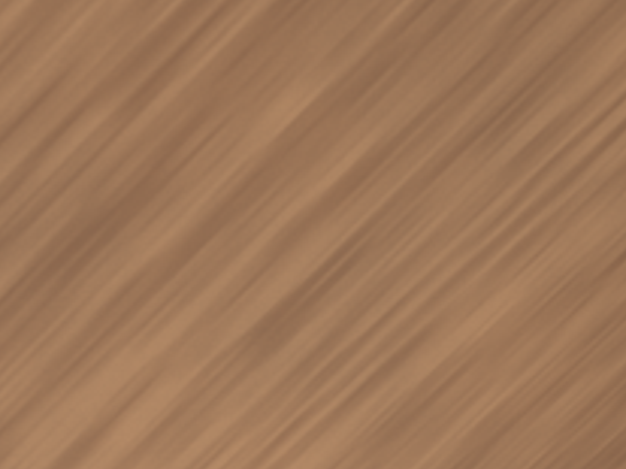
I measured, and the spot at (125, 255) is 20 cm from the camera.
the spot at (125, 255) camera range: 20 cm.
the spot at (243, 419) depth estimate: 20.1 cm.
